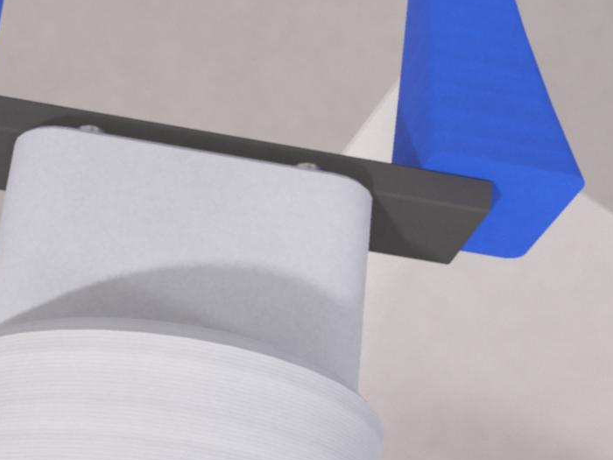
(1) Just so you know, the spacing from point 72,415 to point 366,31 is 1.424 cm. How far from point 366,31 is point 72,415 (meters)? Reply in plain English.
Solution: Roughly 1.424 meters. The 1.424 cm figure must have the wrong number or unit.
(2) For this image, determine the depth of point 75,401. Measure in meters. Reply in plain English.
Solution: It's 0.189 meters away.
